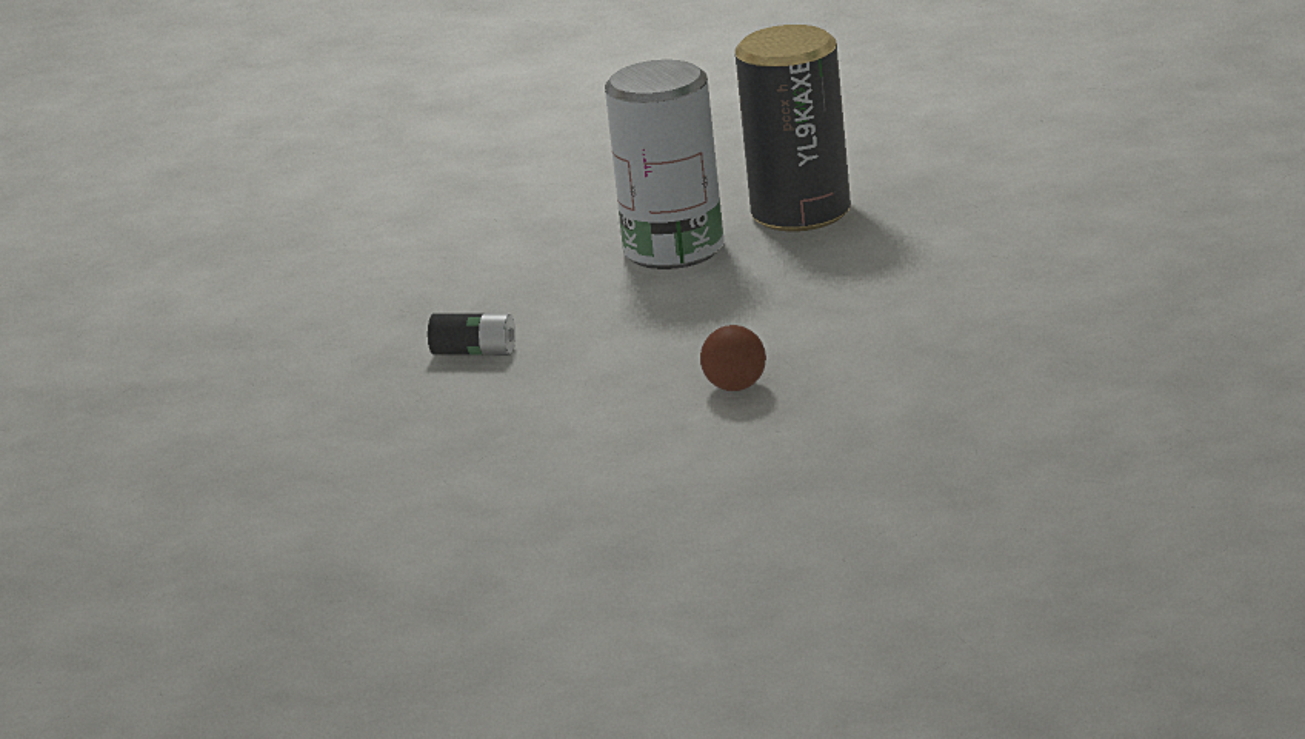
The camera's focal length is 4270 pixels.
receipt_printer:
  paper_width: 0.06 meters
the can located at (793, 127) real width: 0.06 meters
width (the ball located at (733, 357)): 0.04 meters
